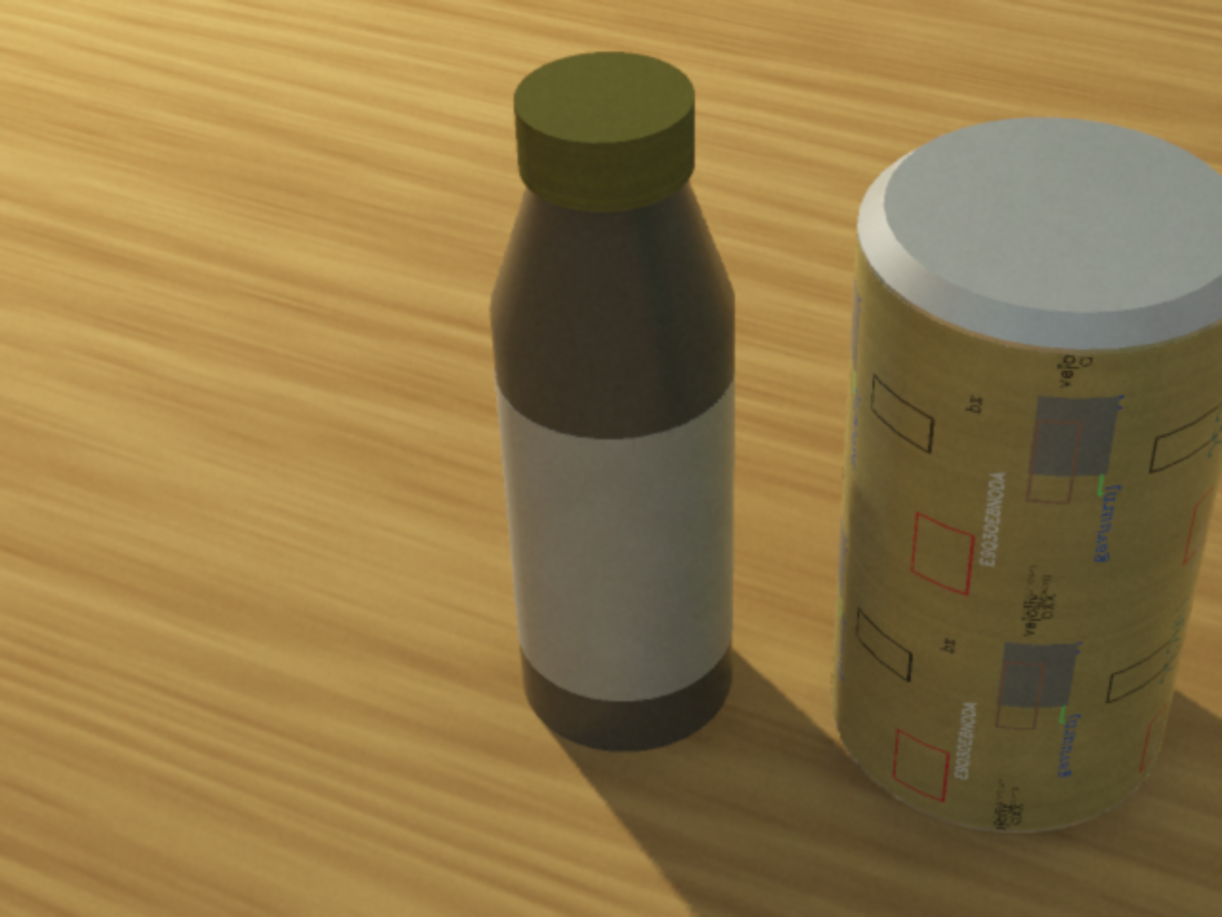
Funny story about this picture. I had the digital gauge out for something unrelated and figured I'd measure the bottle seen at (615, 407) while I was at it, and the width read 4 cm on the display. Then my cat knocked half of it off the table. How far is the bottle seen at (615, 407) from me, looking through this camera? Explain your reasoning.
Real span = 4.0 cm, as given
Edges: (497, 402), (734, 402)
Apparent span = 734 - 497 = 237 px
Focal length ≈ 1970 px
Distance = focal length · real span / apparent span = 1970 · 4.0 / 237 = 33.2 cm
